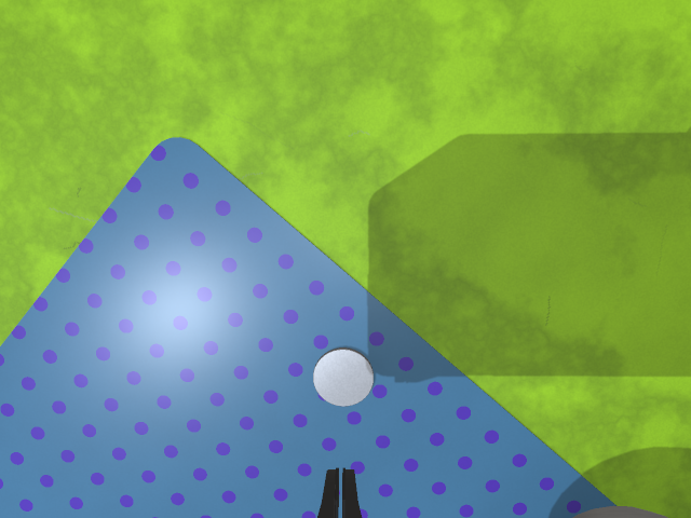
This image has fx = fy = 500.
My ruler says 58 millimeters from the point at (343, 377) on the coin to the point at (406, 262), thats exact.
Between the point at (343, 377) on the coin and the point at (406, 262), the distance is 58 millimeters.
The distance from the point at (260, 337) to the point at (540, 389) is 127 millimeters.
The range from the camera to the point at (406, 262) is 216 millimeters.
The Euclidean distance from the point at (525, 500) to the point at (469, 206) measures 140 millimeters.
